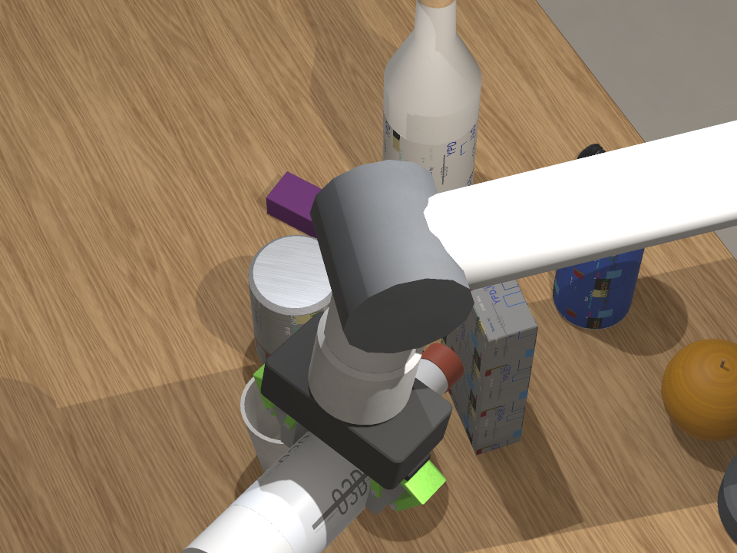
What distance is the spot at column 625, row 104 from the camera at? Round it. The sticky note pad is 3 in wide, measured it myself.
107 in.
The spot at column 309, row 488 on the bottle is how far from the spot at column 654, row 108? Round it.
70 in.
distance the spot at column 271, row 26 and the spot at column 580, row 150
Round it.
12 in.
